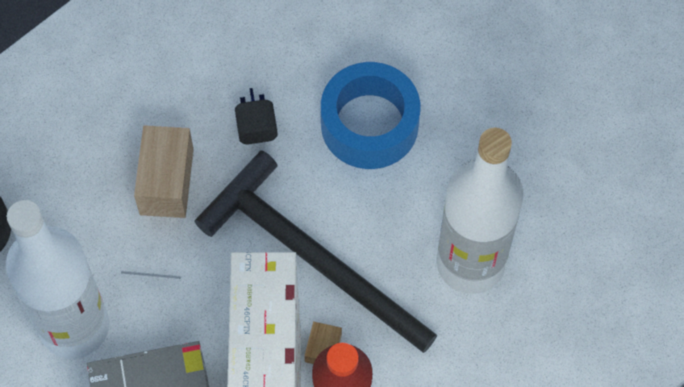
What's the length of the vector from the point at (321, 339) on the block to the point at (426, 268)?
0.15 metres
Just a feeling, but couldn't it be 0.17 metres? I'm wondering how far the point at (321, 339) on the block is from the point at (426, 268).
0.15 metres
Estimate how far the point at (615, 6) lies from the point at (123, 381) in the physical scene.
0.73 metres
